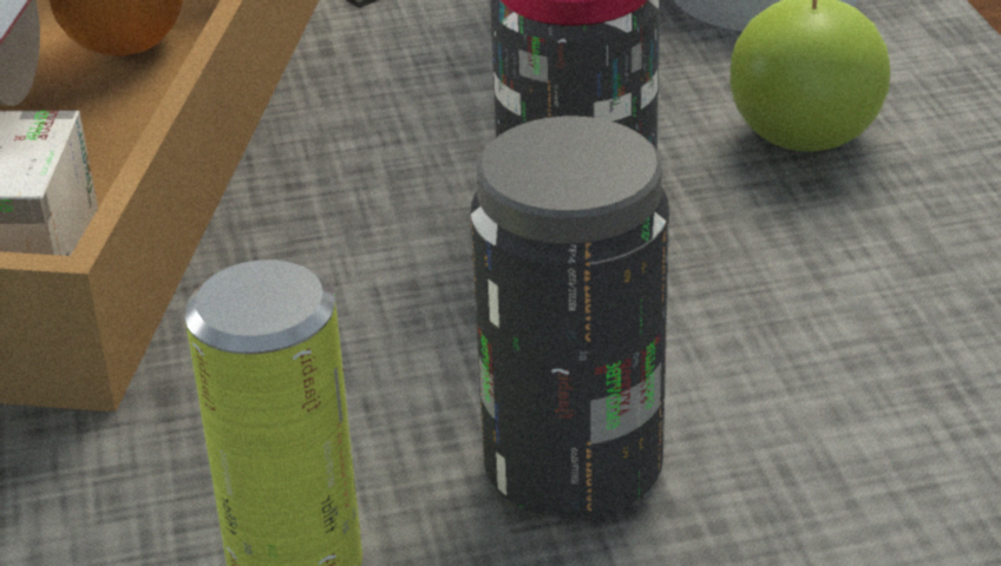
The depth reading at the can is 0.65 meters.
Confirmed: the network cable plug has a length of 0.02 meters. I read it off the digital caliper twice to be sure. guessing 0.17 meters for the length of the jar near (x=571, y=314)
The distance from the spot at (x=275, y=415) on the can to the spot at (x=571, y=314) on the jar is 0.12 meters.
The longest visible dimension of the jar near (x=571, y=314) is 0.16 meters.
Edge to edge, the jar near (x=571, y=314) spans 0.07 meters.
